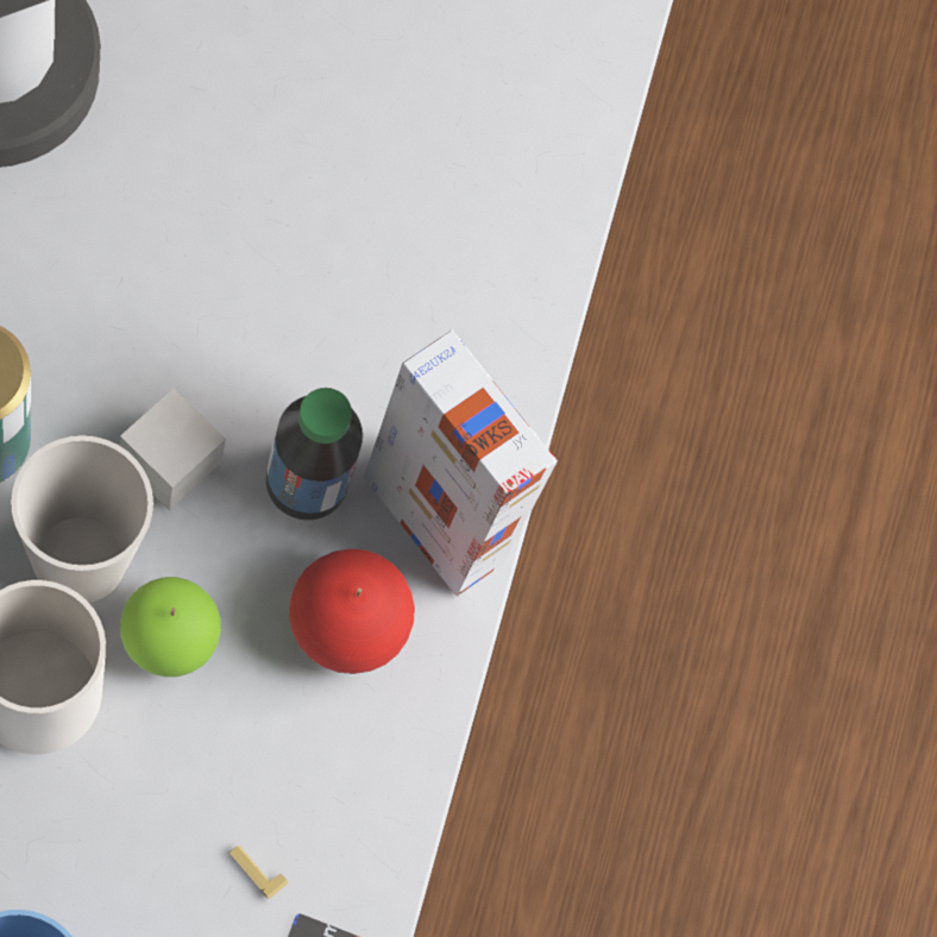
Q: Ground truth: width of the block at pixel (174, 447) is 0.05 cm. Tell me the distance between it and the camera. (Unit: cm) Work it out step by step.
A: 0.05 cm can't be right, so I'll go by the picture.
Actual span: about 4.9 cm
Opposite edges: (145, 472), (204, 418)
Span in pixels = sqrt((204 - 145)^2 + (472 - 418)^2) = 80 px
Focal length: about 2880 px
Distance from the camera = focal length * actual span / span in pixels = 2880 * 4.9 / 80 = 176.4 cm
